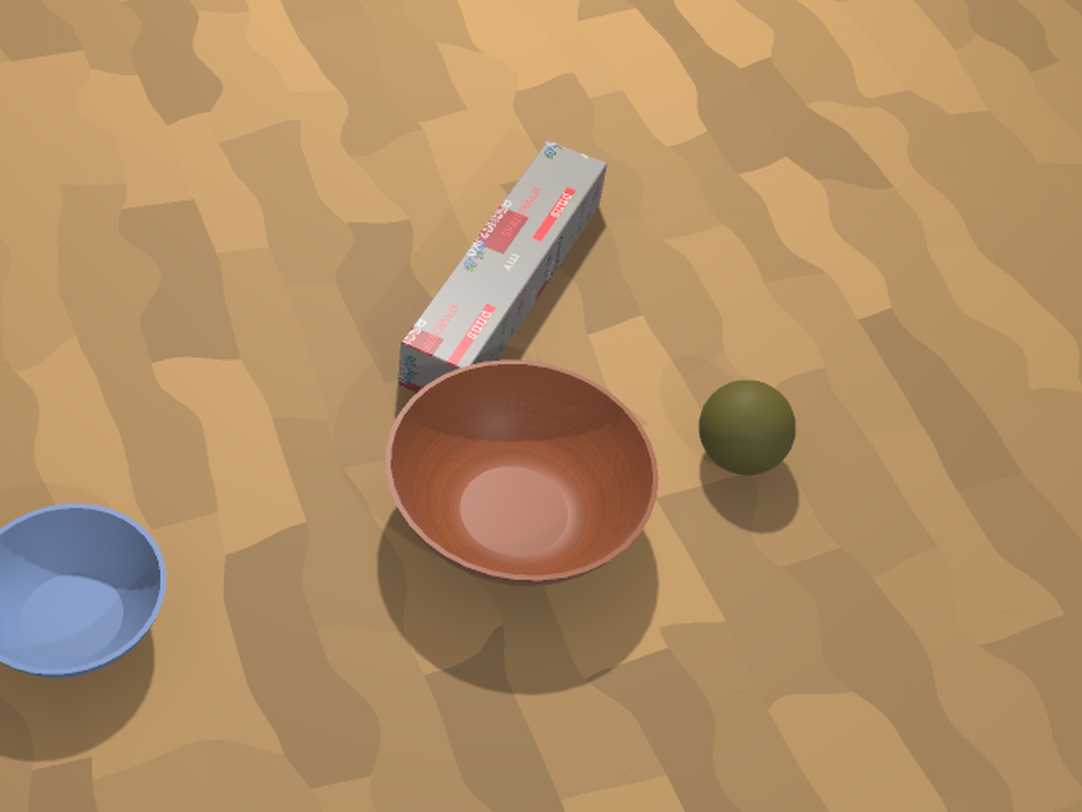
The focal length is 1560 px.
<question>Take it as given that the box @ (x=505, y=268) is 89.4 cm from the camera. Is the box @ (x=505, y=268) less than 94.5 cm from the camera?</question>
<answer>yes</answer>
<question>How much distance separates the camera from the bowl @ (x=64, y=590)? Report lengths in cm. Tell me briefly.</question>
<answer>It's 77.3 cm away.</answer>
